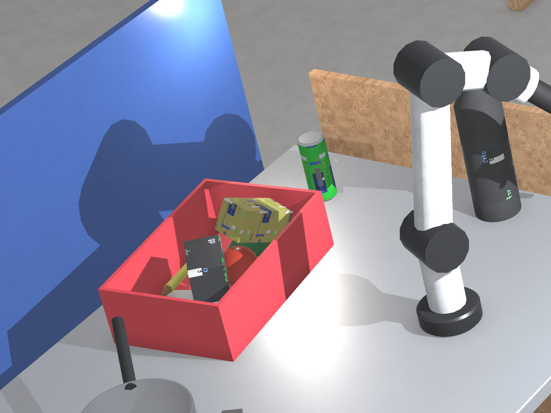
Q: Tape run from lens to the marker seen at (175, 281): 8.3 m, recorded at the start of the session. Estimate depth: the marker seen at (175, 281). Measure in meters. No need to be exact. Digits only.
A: 8.3
